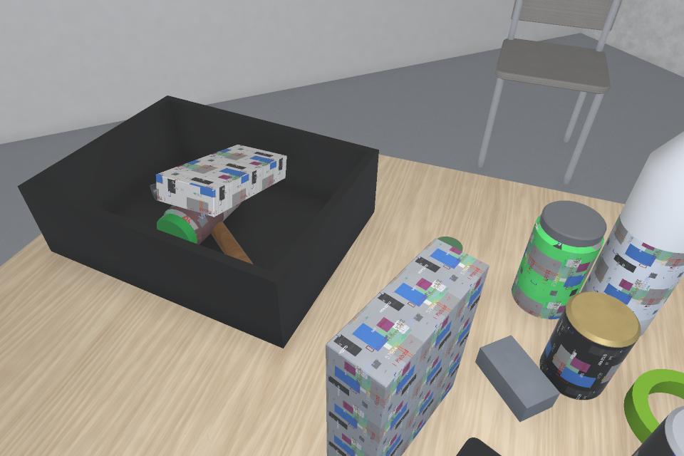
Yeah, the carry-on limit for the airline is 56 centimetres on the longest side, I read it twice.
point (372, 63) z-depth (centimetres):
301
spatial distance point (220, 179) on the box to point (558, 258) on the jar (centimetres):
43
